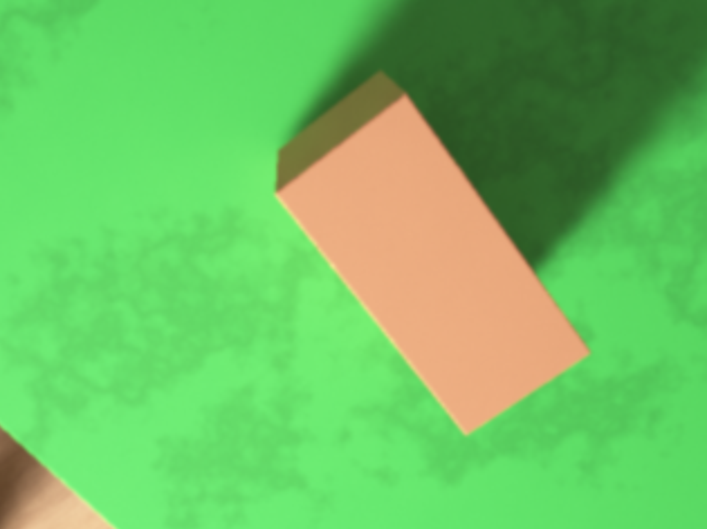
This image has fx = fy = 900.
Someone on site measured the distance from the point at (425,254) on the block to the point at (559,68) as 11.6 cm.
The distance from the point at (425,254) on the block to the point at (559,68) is 11.6 cm.
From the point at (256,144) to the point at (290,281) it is 6 cm.
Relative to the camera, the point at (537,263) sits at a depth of 39.1 cm.
